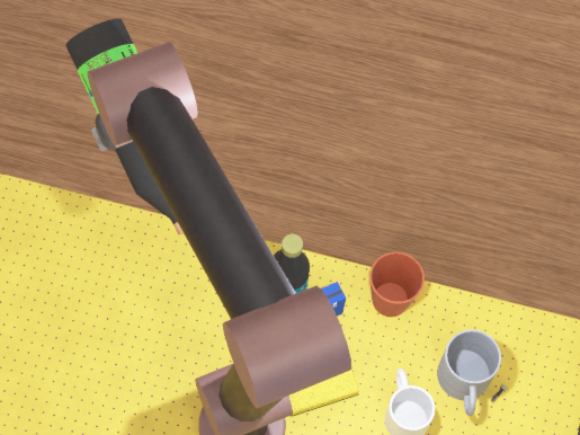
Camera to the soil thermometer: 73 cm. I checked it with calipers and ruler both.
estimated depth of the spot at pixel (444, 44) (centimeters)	353
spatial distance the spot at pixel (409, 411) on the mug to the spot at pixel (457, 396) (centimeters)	8
